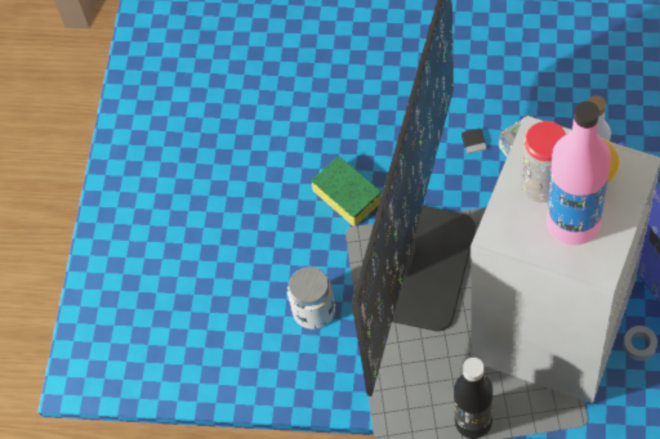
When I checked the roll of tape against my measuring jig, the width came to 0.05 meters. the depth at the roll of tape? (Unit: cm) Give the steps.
True span ≈ 5.0 cm, as given
Edges: (624, 343), (656, 343)
Apparent span = 656 − 624 = 32 px
Focal length ≈ 1550 px
Distance = focal length × true span / apparent span = 1550 × 5.0 / 32 = 242.2 cm
